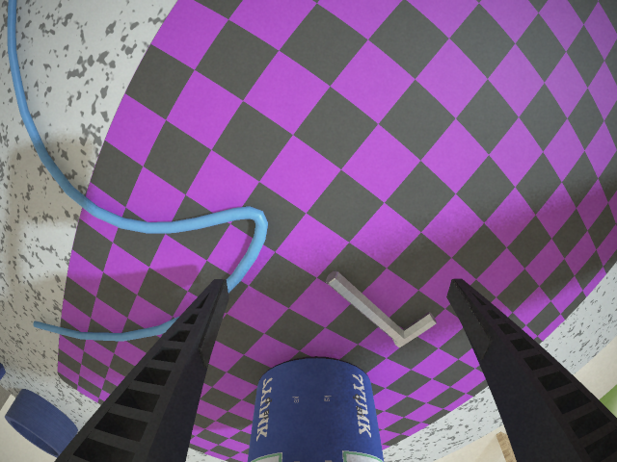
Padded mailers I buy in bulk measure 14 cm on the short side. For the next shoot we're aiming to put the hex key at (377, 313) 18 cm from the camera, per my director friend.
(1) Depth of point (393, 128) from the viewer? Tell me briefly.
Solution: Estimated at 11.5 cm.
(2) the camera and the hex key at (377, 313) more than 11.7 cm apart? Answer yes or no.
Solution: yes
